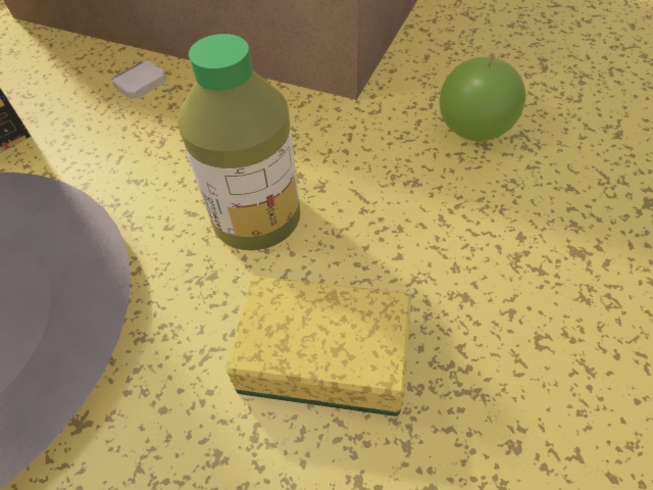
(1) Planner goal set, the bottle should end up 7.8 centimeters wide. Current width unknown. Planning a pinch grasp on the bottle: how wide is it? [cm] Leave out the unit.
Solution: 6
